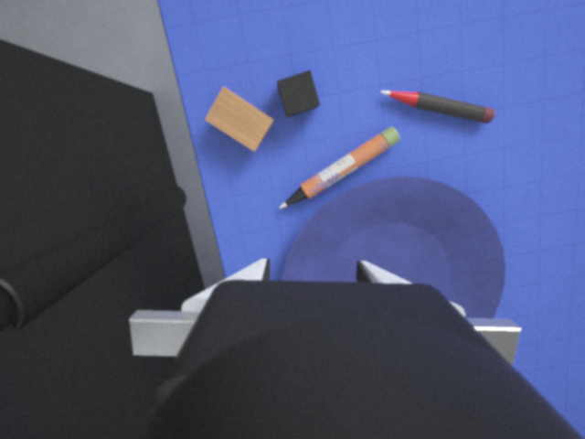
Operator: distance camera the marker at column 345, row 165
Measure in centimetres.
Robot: About 34 cm.
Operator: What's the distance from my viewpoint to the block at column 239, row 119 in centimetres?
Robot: About 31 cm.
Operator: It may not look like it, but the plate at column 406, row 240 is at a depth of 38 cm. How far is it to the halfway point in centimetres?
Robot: 19 cm.
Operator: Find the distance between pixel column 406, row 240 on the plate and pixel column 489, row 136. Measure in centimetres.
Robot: About 15 cm.
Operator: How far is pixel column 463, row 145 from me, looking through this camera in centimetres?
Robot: About 36 cm.
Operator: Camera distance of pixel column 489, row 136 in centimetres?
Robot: About 36 cm.
